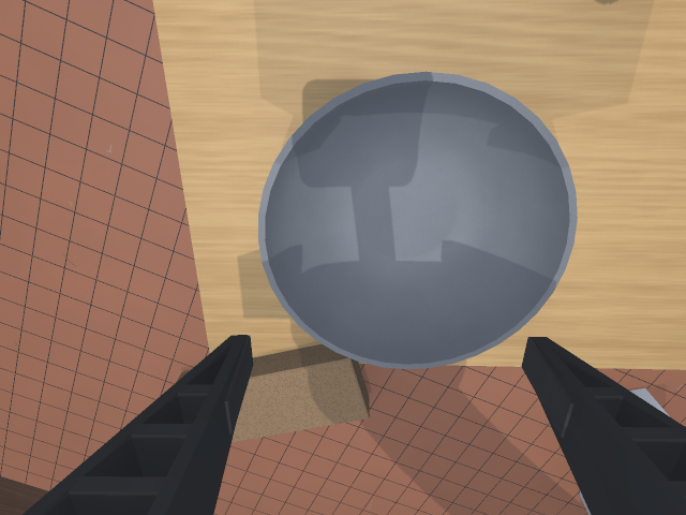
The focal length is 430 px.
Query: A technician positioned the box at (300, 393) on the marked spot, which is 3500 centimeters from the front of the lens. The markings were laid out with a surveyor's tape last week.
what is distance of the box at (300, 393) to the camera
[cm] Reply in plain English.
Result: Roughly 25.2 centimeters. The 3500 centimeters figure must have the wrong number or unit.
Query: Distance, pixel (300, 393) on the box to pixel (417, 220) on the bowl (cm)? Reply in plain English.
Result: The distance is about 12 centimeters.
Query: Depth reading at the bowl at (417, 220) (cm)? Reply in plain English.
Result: Estimated at 22.3 centimeters.
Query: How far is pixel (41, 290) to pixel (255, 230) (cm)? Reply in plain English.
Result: Straight line: 13.7 centimeters.
